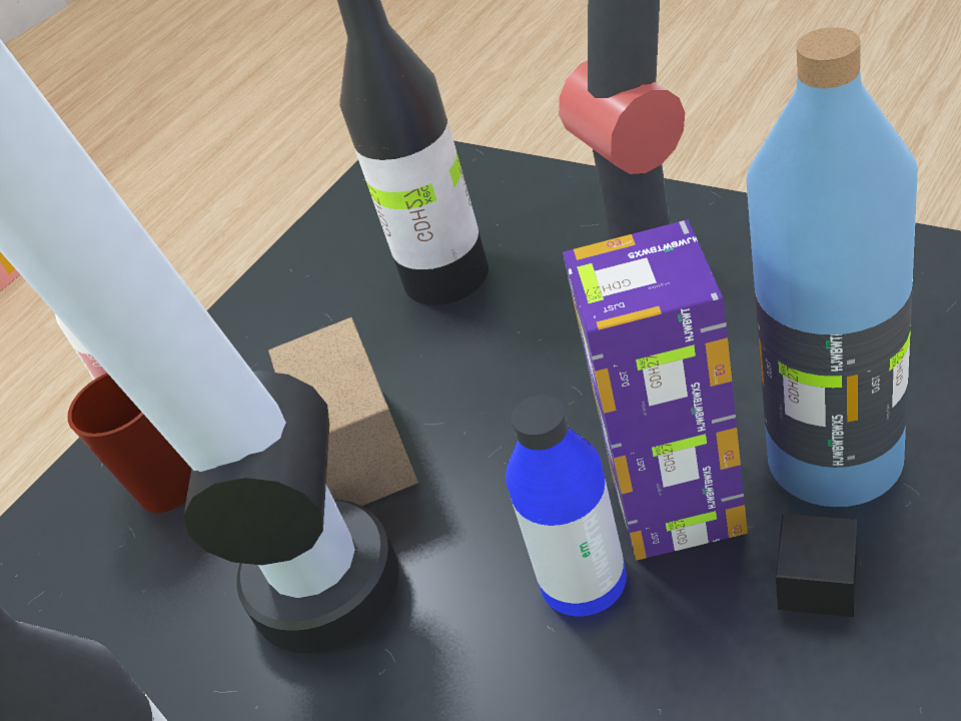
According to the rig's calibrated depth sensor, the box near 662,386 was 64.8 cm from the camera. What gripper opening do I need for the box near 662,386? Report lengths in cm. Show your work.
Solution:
Depth ≈ 64.8 cm (from the question)
Opposite edges: (597, 404), (731, 374)
Size in pixels = sqrt((731 - 597)^2 + (404 - 374)^2) = 137 px
Focal length ≈ 1160 px
True size = depth * size in pixels / focal length = 64.8 * 137 / 1160 = 7.7 cm
